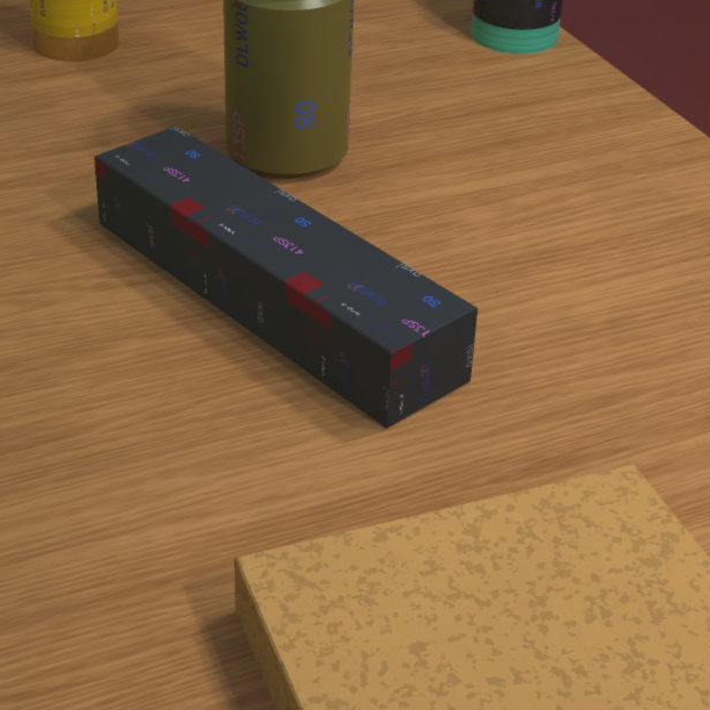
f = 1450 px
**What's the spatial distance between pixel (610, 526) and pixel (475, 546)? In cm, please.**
4.7 centimeters

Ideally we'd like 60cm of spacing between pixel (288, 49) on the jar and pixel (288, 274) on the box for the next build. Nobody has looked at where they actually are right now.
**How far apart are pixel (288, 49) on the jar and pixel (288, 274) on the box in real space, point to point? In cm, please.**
14.1 centimeters

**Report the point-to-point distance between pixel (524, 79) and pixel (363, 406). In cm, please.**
31.5 centimeters

